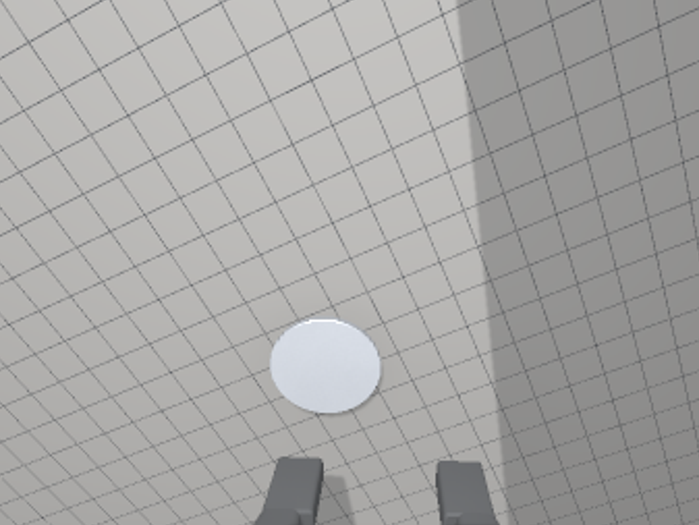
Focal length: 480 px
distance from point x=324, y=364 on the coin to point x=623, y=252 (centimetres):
7
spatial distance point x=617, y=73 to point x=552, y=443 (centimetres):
8.6
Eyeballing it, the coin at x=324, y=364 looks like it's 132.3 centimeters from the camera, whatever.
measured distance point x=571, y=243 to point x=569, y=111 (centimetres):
2.7
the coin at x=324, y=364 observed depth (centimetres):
11
